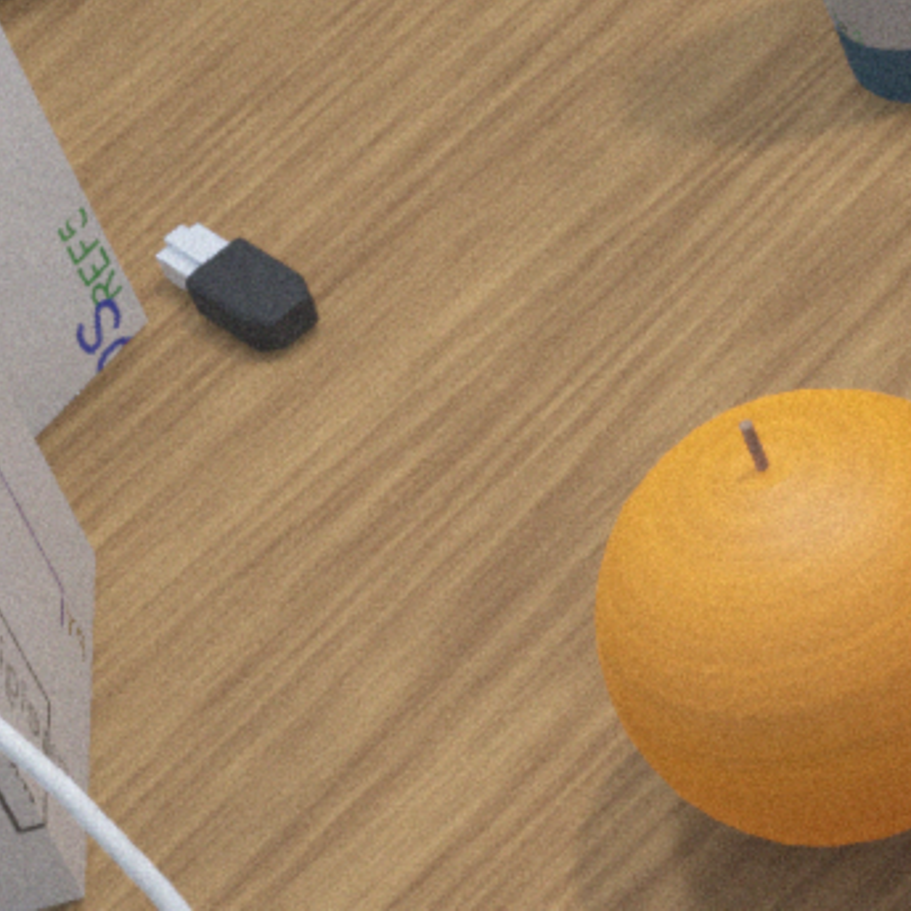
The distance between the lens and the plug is 119.6 centimetres.
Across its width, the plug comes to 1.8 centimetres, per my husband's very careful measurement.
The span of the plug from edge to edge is 1.8 centimetres.
